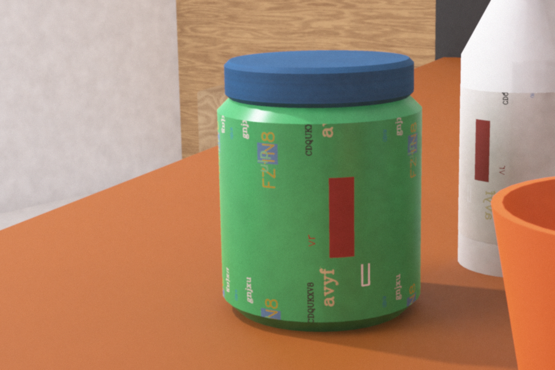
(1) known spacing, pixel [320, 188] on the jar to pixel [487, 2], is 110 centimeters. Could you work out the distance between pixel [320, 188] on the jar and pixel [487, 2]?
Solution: 110 centimeters
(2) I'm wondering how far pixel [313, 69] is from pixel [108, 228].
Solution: 22 centimeters
